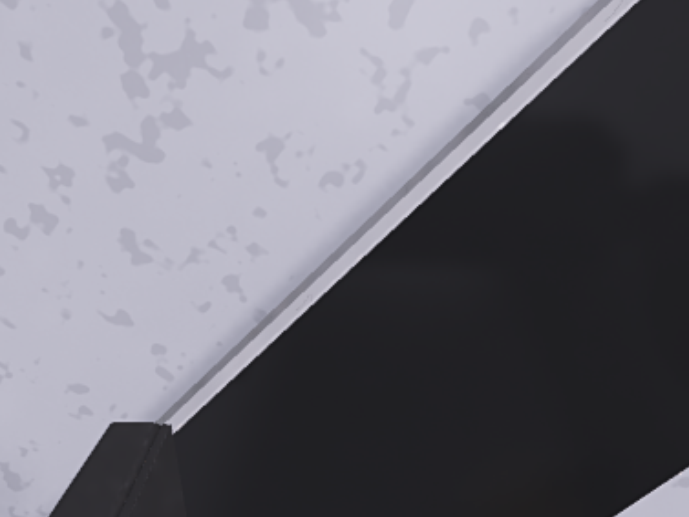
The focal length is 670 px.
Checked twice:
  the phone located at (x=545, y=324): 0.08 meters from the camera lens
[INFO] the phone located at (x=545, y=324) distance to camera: 0.08 meters
